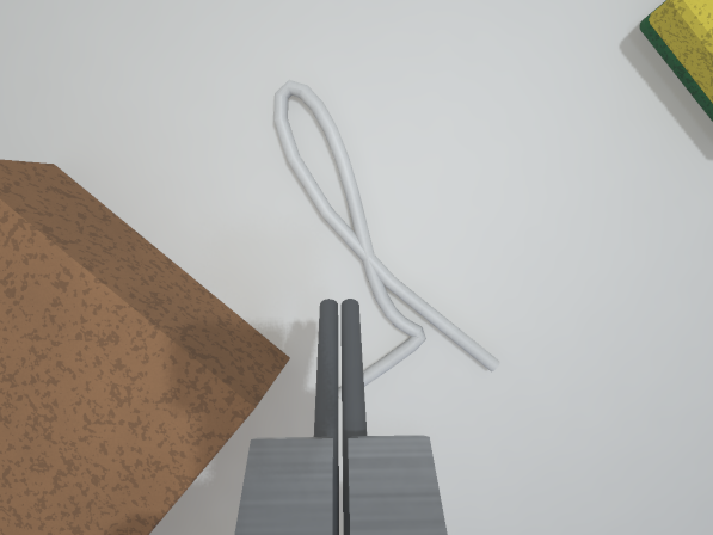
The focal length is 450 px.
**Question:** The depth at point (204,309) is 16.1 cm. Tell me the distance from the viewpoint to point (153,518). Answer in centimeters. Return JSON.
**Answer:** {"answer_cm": 14.4}

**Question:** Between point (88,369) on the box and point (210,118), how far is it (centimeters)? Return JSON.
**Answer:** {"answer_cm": 9.6}

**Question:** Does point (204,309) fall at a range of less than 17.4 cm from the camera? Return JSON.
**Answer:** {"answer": true}

